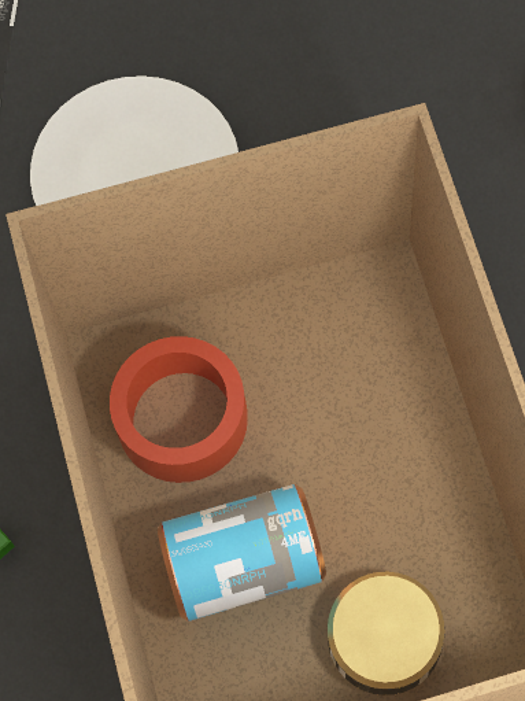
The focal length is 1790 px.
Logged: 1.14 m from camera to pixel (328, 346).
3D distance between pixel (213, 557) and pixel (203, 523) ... 0.02 m
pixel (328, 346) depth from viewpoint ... 1.14 m
